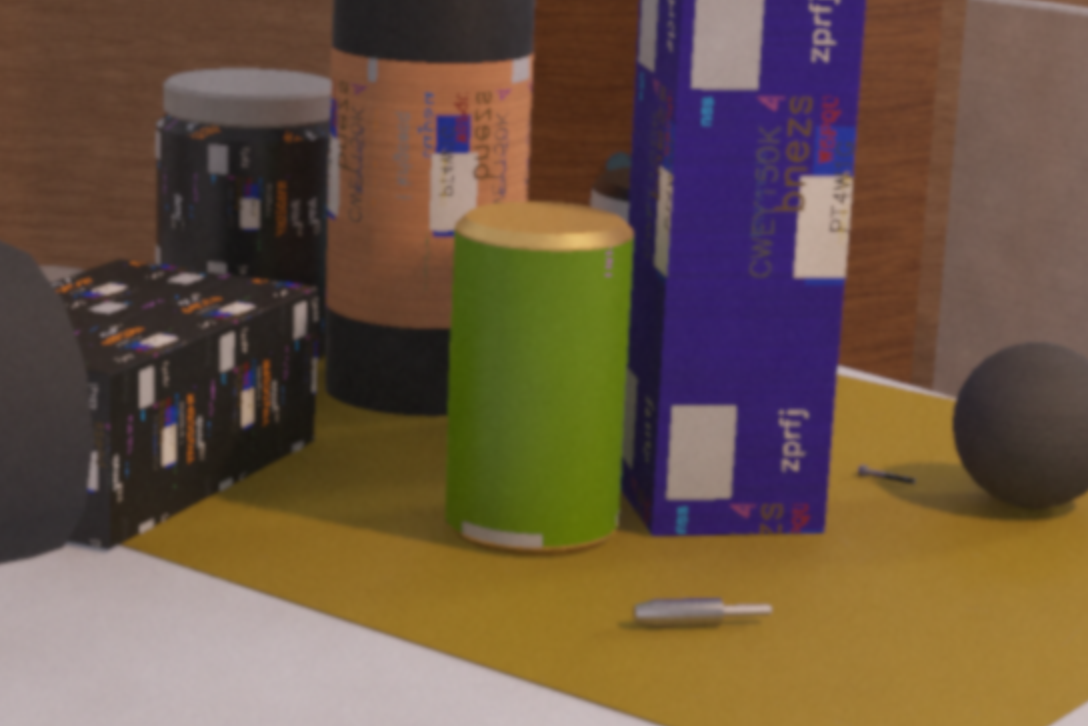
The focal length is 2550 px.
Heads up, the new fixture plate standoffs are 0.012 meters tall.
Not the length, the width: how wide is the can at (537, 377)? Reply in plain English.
The physical width of the can at (537, 377) comes out to 0.064 meters.
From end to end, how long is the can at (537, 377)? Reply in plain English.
Along its longest axis, the can at (537, 377) measures 0.13 meters.
